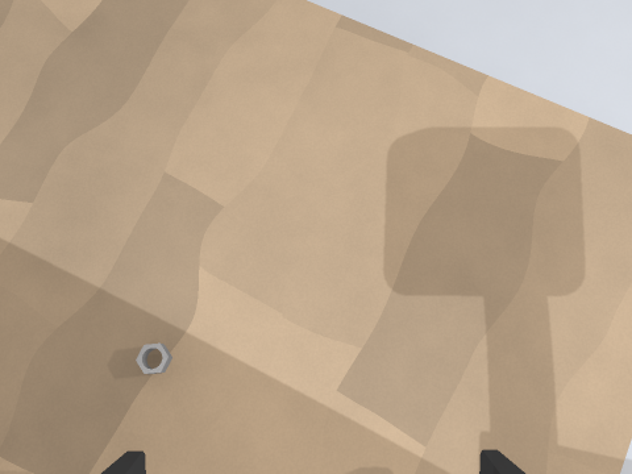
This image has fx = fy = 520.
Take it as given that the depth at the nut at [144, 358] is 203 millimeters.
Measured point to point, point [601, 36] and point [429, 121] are 93 millimeters apart.
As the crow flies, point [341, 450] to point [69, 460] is 103 millimeters.
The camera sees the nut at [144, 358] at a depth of 203 millimeters.
